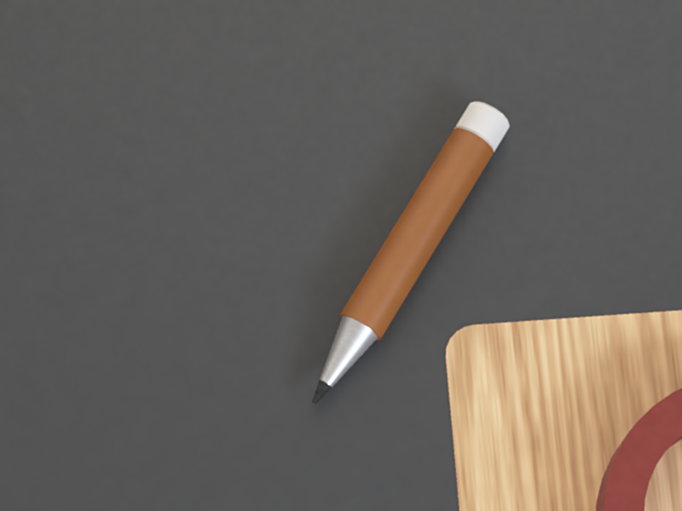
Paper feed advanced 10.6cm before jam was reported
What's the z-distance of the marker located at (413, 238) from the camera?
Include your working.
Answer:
Physical size ≈ 1.7 cm
Opposite edges: (384, 243), (423, 267)
Size in pixels = √((423 − 384)² + (267 − 243)²) = 46 px
Focal length ≈ 1930 px
Distance from the camera = focal length × physical size / size in pixels = 1930 × 1.7 / 46 = 71.3 cm
